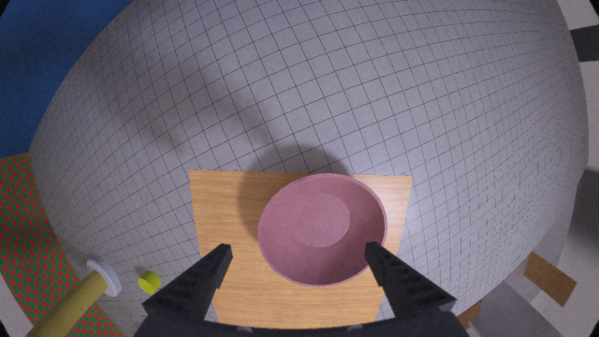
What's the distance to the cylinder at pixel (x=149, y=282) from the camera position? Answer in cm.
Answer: Approx. 22 cm
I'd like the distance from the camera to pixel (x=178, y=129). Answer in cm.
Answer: Approx. 20.1 cm
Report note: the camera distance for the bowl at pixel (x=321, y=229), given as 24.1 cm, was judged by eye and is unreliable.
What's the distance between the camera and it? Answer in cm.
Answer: Approx. 21.9 cm
